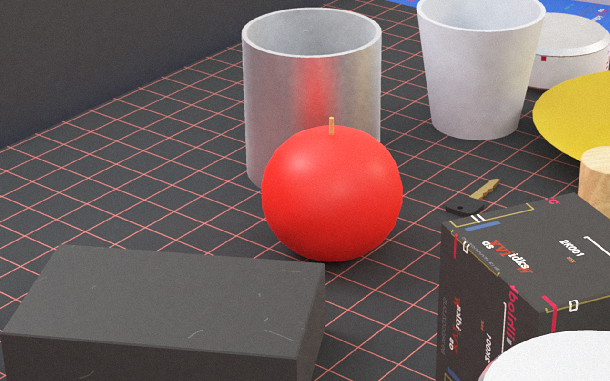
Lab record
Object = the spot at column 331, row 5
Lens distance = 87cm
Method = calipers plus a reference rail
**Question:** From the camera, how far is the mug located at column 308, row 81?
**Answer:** 60cm

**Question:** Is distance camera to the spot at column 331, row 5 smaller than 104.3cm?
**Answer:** yes

